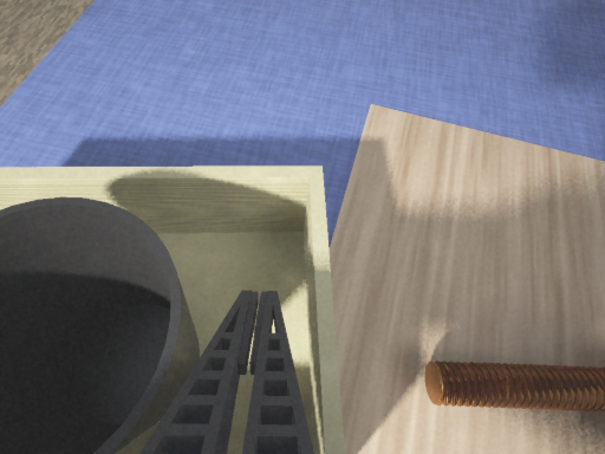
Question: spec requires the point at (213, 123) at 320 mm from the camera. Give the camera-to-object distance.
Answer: 255 mm

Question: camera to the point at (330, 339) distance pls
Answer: 126 mm

